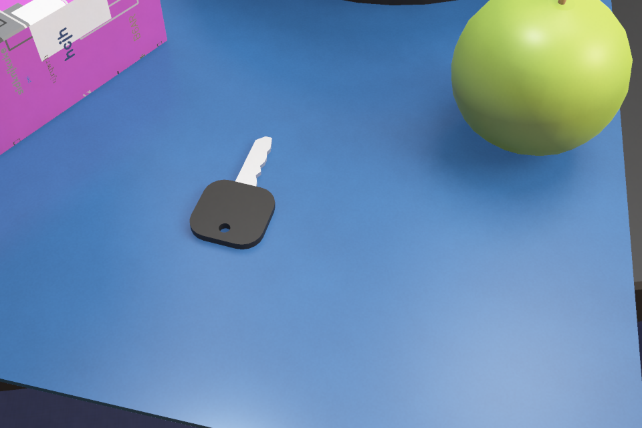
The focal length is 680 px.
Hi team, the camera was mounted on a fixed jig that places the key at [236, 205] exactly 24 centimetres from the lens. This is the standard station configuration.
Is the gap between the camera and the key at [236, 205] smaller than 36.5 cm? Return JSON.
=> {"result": true}
